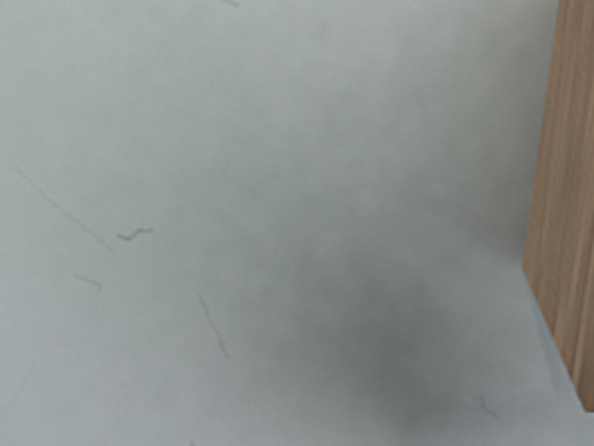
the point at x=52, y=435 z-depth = 0.17 meters.
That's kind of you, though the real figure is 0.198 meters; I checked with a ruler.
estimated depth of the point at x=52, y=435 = 0.198 meters.
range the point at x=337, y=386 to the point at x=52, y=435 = 0.061 meters.
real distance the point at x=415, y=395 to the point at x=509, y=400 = 0.021 meters.
